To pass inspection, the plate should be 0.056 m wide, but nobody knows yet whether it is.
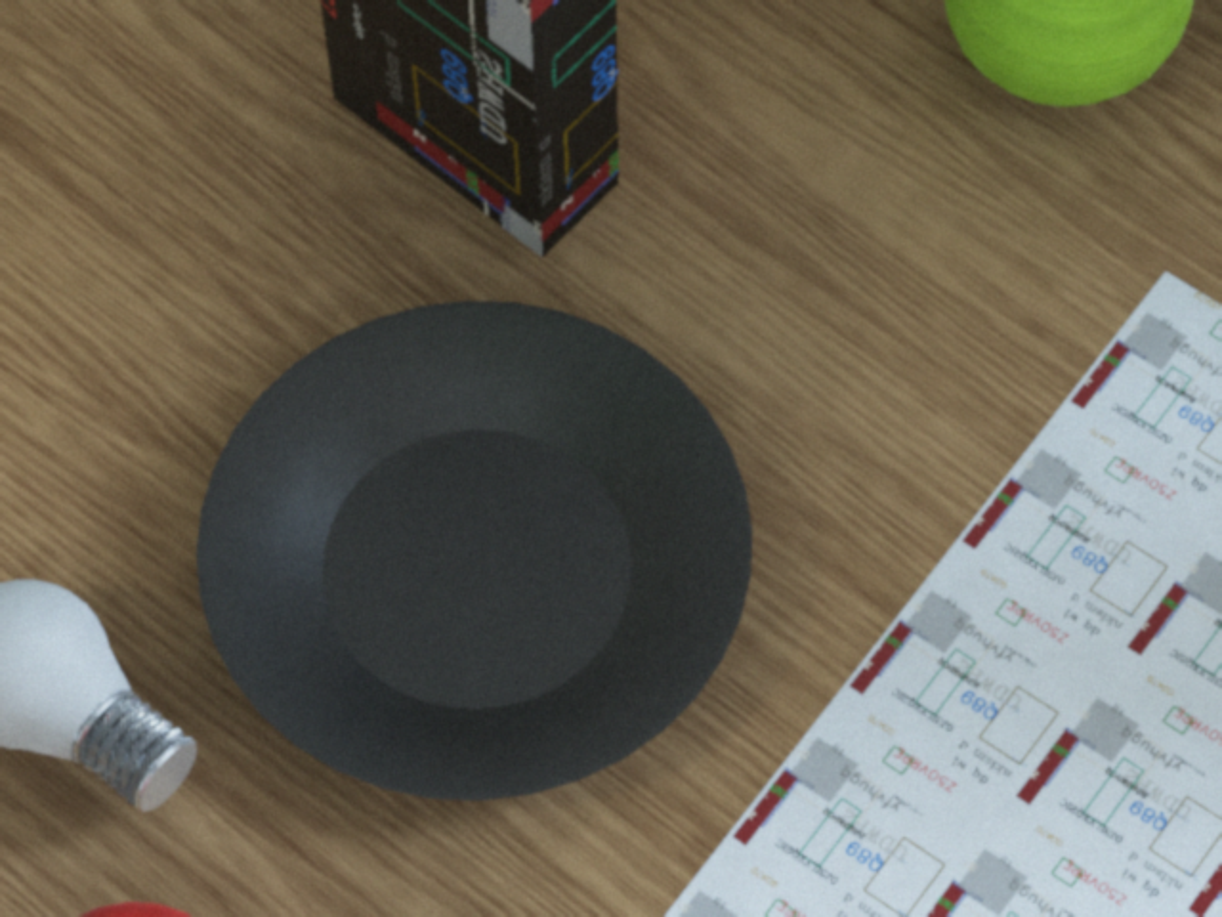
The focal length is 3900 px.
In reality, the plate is 0.163 m wide.
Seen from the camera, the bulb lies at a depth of 1.108 m.
